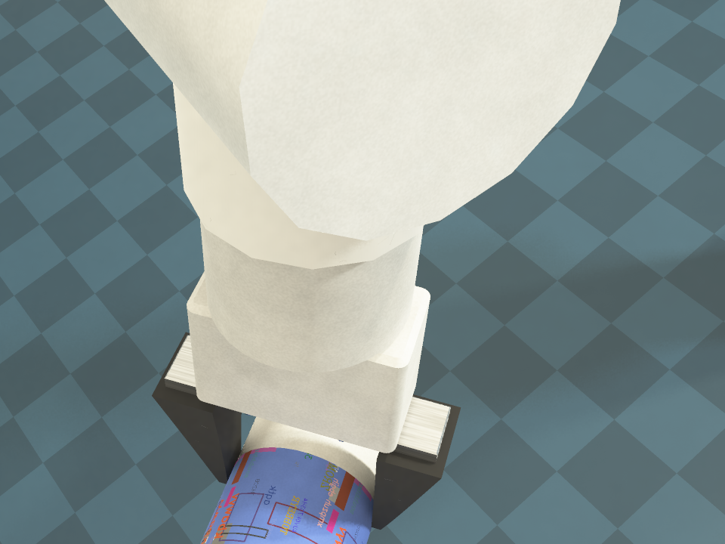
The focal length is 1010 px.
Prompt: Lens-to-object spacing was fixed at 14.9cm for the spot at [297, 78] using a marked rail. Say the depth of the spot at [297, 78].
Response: 14.9cm.

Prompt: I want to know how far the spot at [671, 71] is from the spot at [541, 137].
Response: About 53cm.

